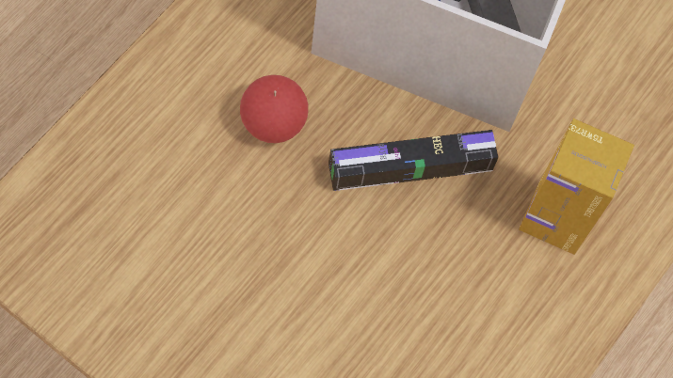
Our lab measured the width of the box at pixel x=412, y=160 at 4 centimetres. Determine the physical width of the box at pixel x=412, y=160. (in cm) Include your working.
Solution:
Actual span = 4.0 cm (given)
So the width is 4.0 cm.
